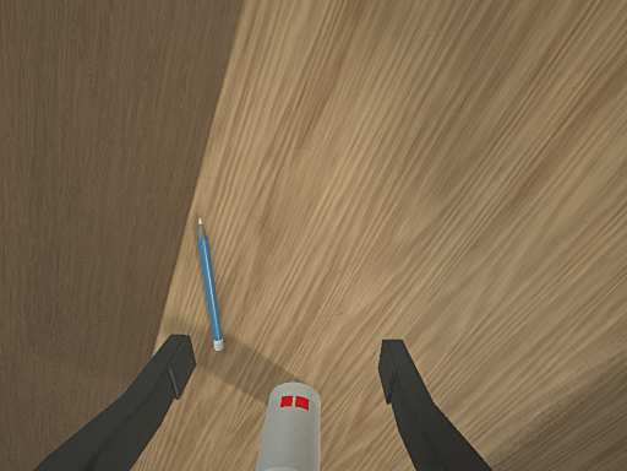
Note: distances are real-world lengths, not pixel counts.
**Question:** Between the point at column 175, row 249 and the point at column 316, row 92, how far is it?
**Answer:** 47.5 in

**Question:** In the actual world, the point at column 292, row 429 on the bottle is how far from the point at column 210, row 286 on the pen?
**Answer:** 5.9 in

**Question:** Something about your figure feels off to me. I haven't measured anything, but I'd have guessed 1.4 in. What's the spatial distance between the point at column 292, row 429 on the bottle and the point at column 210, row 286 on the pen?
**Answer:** 5.9 in

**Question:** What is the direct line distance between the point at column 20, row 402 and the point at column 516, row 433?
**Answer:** 103.9 in

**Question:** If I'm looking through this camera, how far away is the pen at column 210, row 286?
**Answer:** 9 in

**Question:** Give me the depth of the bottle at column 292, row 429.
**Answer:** 9.4 in

